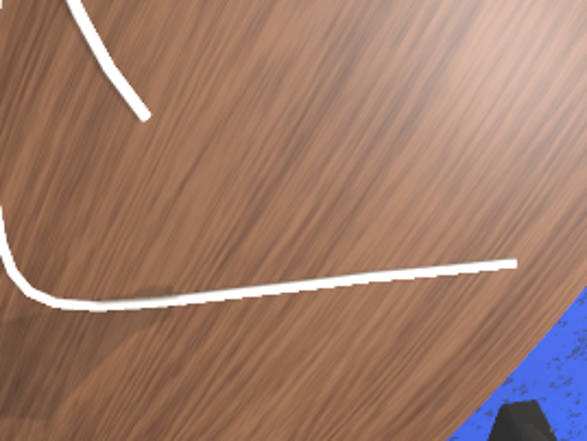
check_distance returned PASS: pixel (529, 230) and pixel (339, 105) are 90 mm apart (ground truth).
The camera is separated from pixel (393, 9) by 169 mm.
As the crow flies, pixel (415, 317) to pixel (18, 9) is 175 mm.
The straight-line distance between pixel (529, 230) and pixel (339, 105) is 90 mm.
